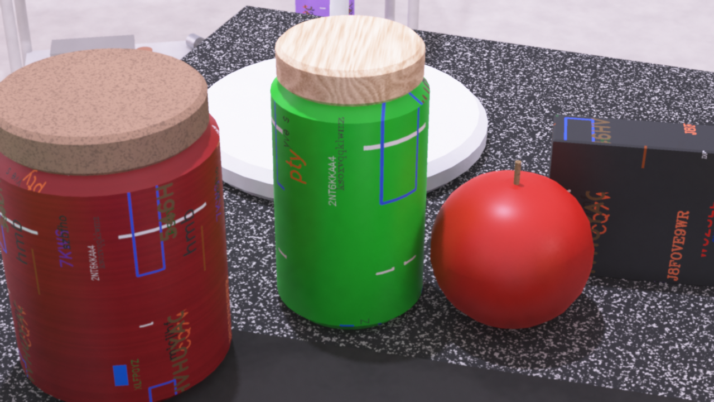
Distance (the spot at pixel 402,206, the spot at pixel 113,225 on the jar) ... 12 cm
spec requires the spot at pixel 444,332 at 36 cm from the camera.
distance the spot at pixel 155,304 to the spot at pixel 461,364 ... 13 cm
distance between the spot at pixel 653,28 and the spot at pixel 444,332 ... 200 cm
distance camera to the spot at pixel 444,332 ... 51 cm
